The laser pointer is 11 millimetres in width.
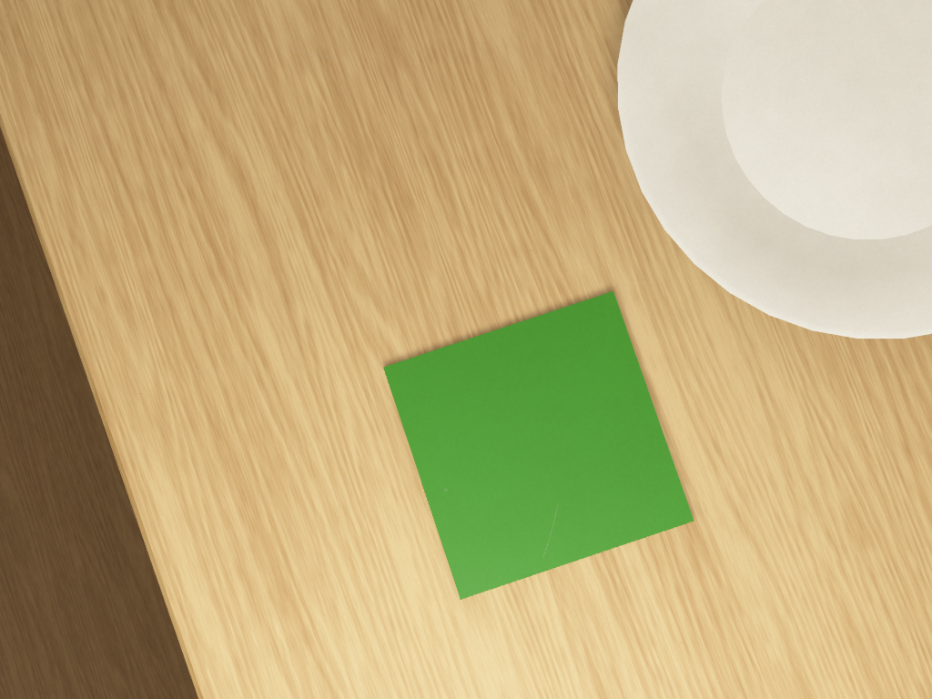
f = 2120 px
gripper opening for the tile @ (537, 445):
94 millimetres
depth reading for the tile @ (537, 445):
815 millimetres
